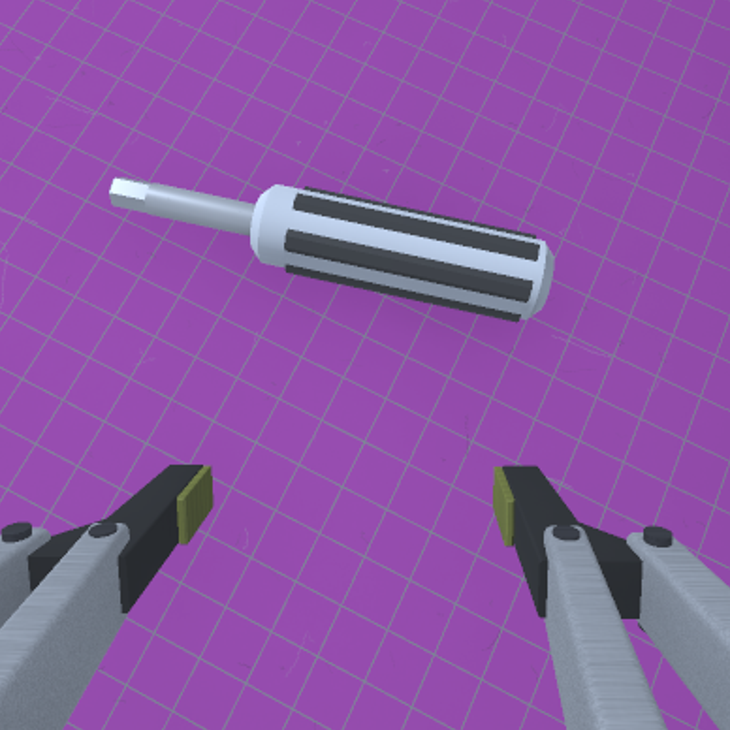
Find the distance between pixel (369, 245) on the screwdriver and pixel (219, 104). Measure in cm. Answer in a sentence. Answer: That's roughly 7.2 cm.
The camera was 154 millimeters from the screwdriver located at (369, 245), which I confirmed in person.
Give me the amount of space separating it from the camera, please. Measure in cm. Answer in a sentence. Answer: It's 15.4 cm away.
